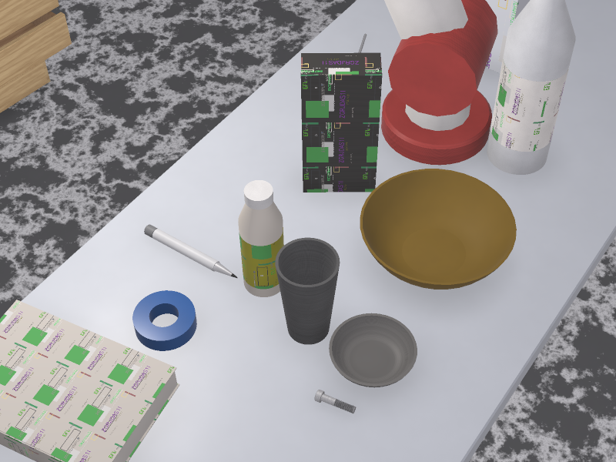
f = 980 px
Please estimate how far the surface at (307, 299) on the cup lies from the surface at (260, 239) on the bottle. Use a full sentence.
From the surface at (307, 299) on the cup to the surface at (260, 239) on the bottle it is 8.8 cm.
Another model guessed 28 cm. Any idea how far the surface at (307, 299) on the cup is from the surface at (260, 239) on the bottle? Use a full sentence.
The surface at (307, 299) on the cup and the surface at (260, 239) on the bottle are 8.8 cm apart.
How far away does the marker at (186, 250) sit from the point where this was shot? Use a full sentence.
The range from the camera to the marker at (186, 250) is 112.8 cm.
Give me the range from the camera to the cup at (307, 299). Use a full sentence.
The distance between the lens and the cup at (307, 299) is 98.2 cm.
